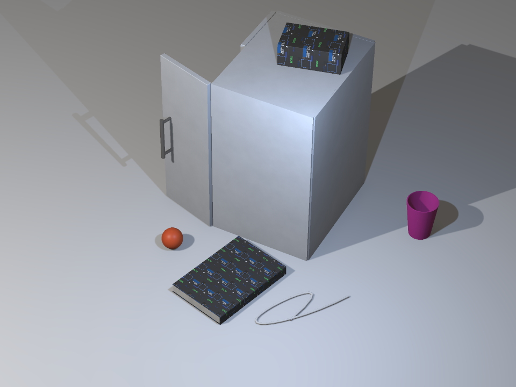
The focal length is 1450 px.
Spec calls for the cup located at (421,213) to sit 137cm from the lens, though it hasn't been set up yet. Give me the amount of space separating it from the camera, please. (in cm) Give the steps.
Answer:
Physical size ~ 12.8 cm
Edges: (422, 191), (422, 239)
Size in the image = 239 - 191 = 48 px
Distance = focal length * physical size / size in the image = 1450 * 12.8 / 48 = 386.7 cm
